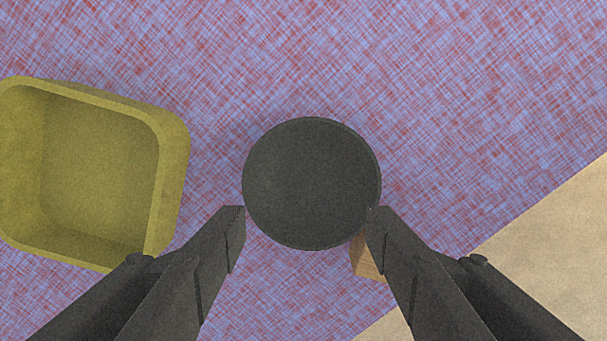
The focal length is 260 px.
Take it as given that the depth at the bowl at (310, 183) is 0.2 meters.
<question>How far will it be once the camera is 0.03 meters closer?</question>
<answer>That would be 0.17 meters.</answer>
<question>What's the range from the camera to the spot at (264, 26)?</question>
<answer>That's 0.179 meters.</answer>
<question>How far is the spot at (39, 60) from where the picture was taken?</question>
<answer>Depth: 0.19 meters.</answer>
